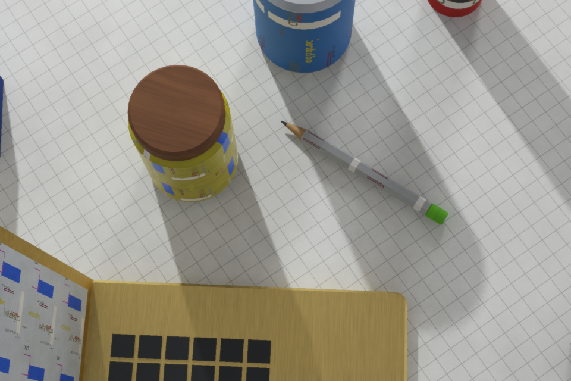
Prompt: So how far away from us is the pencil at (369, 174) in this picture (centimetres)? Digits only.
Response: 70.6

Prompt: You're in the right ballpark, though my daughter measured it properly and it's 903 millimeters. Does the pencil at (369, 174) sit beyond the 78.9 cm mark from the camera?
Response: Yes.

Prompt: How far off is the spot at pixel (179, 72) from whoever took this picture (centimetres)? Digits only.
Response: 79.8

